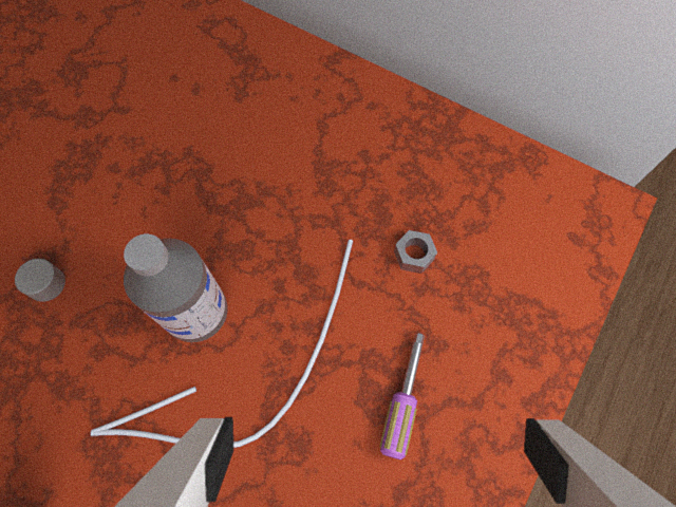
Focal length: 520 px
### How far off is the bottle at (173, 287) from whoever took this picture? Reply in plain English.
The scene depth at the bottle at (173, 287) is 42.2 cm.

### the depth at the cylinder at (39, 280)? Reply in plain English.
The cylinder at (39, 280) is at a depth of 52.8 cm.

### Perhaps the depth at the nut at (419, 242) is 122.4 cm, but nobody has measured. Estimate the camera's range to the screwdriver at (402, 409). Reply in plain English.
In camera coordinates, the screwdriver at (402, 409) has a depth of 48.4 cm.

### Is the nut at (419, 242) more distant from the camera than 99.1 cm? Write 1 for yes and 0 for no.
0

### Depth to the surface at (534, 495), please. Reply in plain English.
The z-distance from the camera to the surface at (534, 495) is 130.1 cm.

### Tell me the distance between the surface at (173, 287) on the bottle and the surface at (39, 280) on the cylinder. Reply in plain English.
The straight-line distance between the surface at (173, 287) on the bottle and the surface at (39, 280) on the cylinder is 20 cm.

